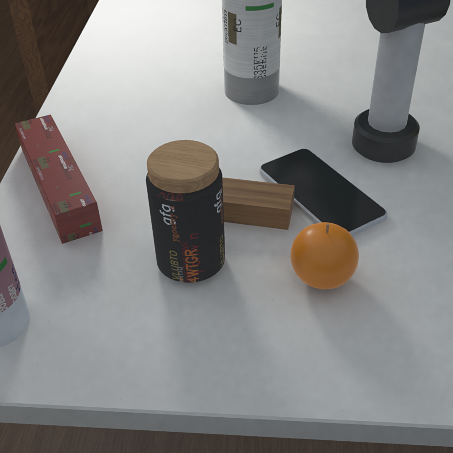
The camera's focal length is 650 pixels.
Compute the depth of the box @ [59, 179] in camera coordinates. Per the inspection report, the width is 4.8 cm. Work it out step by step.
True span ≈ 4.8 cm (as stated)
Edges: (37, 186), (79, 168)
Apparent span = √((79 - 37)² + (186 - 168)²) = 46 px
Depth = focal length × true span / apparent span = 650 × 4.8 / 46 = 67.8 cm
